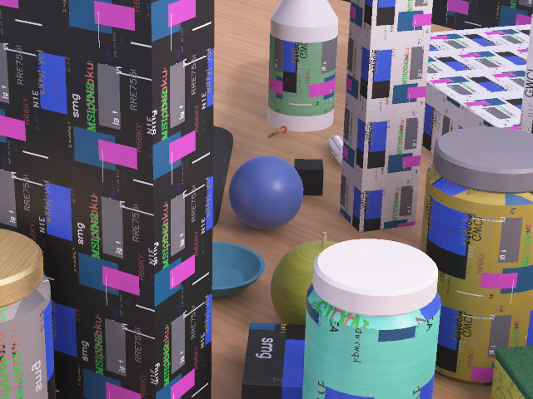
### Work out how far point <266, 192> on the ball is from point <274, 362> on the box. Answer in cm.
About 21.4 cm, straight-line.

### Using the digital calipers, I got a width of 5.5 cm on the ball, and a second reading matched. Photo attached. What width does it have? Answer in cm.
It's 5.5 cm, as stated.

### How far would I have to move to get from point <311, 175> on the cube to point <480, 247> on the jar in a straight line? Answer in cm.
Straight line: 31.4 cm.

